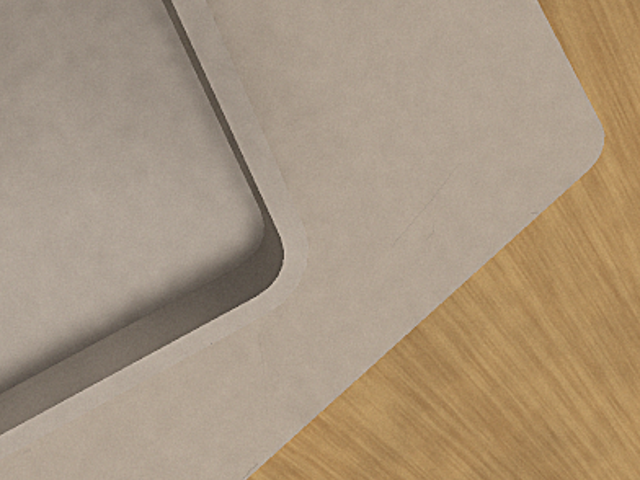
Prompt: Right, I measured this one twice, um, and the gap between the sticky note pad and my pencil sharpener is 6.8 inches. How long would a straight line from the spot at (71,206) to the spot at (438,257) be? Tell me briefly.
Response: Taking depth into account, the spot at (71,206) and the spot at (438,257) are 4.5 inches apart.

